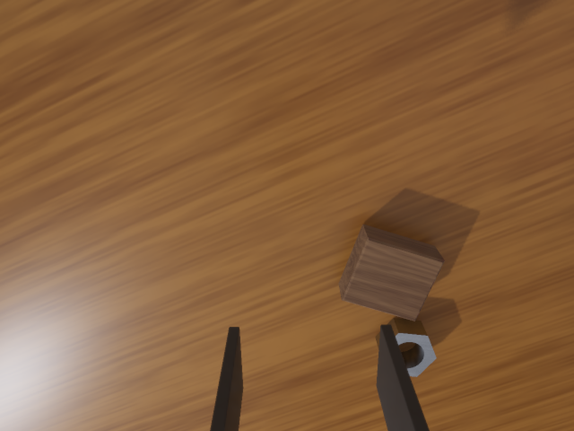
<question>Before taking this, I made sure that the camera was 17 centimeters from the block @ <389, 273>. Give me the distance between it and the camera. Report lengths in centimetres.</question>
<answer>17 cm</answer>
